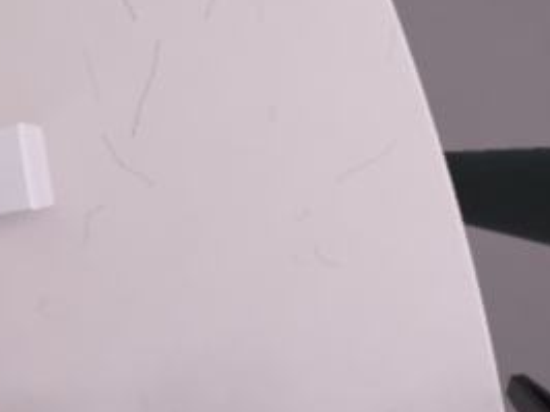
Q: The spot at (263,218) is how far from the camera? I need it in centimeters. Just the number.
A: 16.6
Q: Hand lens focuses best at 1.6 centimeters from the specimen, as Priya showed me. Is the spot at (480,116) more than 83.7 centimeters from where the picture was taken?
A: yep
